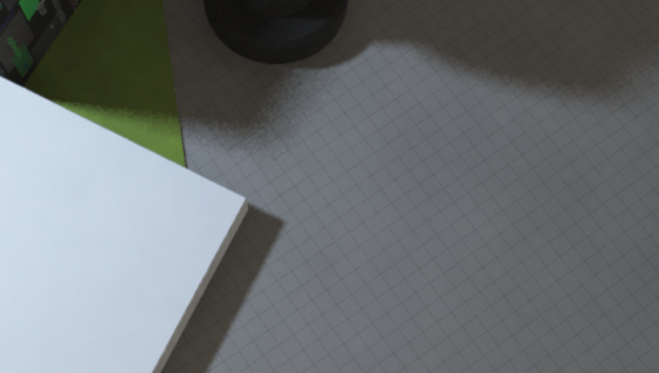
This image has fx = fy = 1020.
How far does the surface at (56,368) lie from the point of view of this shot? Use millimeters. The camera is 639 mm from the surface at (56,368).
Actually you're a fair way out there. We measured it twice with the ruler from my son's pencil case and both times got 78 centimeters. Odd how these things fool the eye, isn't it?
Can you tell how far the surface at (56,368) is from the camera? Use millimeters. That's 780 mm.
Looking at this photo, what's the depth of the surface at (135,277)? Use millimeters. 803 mm.
